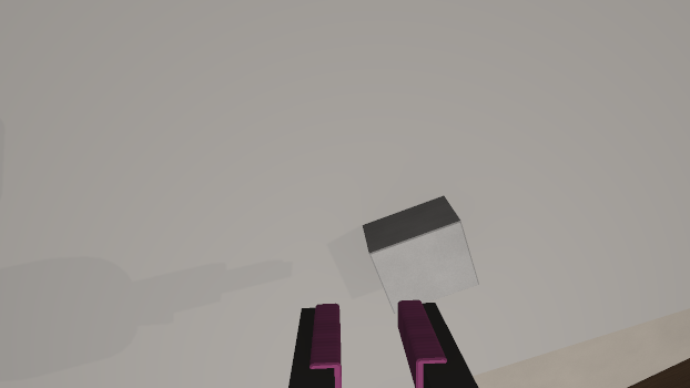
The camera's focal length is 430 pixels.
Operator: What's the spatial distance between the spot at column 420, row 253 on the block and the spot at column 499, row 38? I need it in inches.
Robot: 4.4
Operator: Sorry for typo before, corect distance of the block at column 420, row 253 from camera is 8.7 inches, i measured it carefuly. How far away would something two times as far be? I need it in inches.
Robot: 17.4
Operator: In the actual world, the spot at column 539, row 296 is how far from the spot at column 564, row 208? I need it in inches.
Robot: 2.5
